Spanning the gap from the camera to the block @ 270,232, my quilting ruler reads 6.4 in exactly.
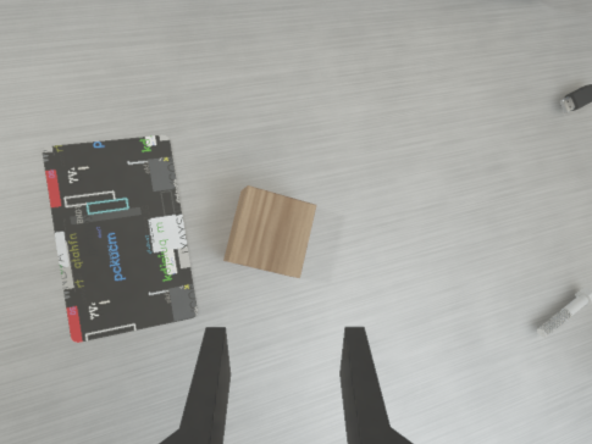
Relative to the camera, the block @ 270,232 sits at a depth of 6.4 in.
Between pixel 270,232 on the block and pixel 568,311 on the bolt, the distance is 5.8 in.
